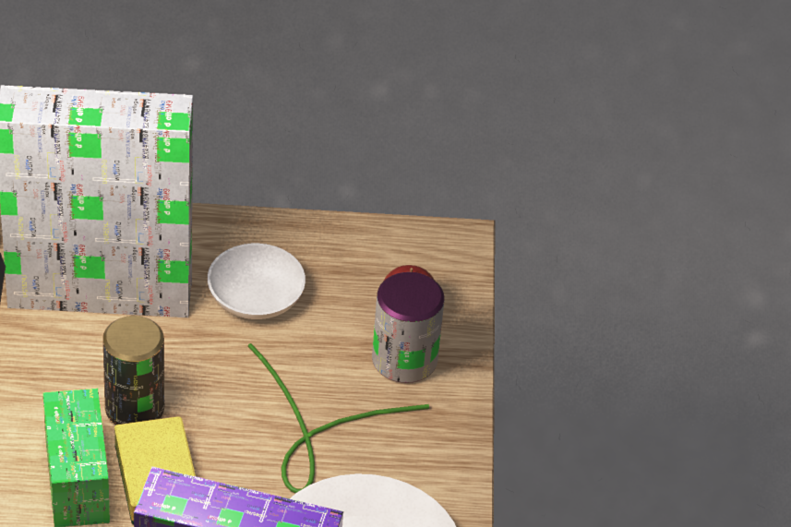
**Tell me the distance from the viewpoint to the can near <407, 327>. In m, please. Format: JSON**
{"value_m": 2.95}

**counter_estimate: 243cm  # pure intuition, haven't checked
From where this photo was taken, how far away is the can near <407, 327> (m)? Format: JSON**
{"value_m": 2.95}

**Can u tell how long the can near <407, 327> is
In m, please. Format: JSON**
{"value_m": 0.13}

